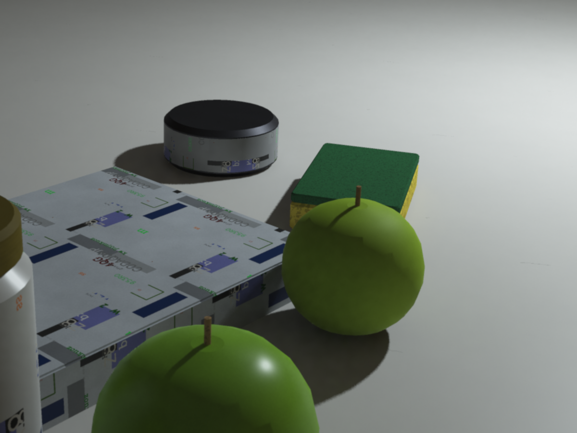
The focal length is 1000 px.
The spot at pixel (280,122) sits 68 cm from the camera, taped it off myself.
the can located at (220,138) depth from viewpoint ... 56.6 cm
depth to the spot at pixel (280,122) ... 68 cm
